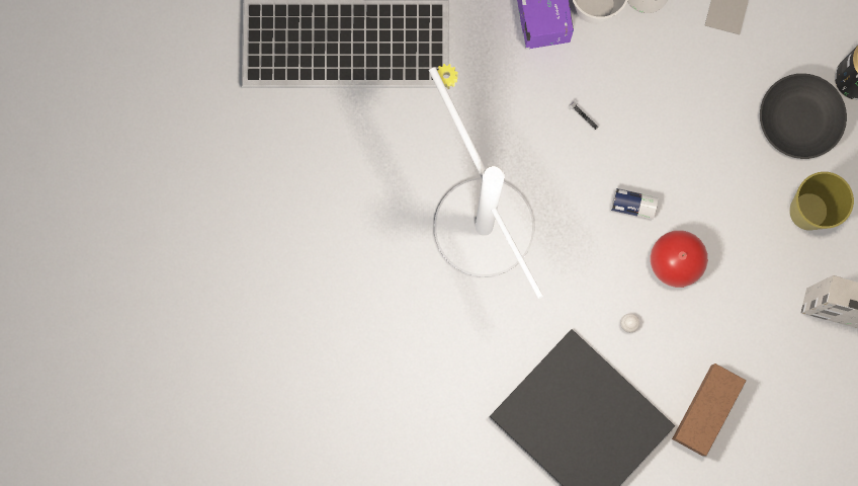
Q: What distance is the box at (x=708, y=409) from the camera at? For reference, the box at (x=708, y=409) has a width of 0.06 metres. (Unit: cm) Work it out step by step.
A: True span = 6.0 cm, as given
Opposite edges: (692, 400), (726, 418)
Span in pixels = sqrt((726 - 692)^2 + (418 - 400)^2) = 38 px
Focal length: about 1730 px
Distance = focal length * true span / span in pixels = 1730 * 6.0 / 38 = 273.2 cm
